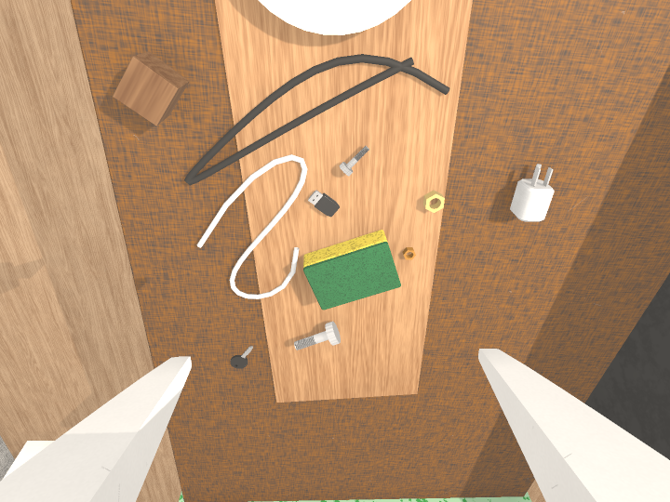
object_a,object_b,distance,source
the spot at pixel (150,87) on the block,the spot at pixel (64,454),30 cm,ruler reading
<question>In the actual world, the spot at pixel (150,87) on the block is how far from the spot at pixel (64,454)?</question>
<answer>30 cm.</answer>
